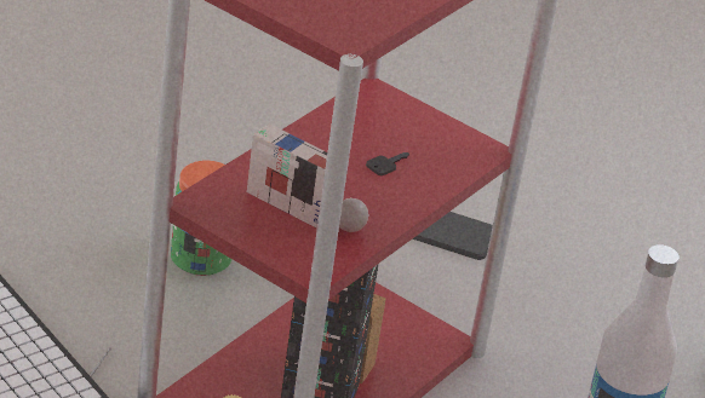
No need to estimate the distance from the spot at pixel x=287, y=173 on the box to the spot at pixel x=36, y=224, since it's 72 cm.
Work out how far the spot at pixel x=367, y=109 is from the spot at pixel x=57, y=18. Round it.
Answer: 102 cm
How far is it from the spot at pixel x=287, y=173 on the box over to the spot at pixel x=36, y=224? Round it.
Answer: The answer is 72 cm.
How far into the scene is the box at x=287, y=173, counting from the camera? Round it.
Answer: It's 279 cm away.
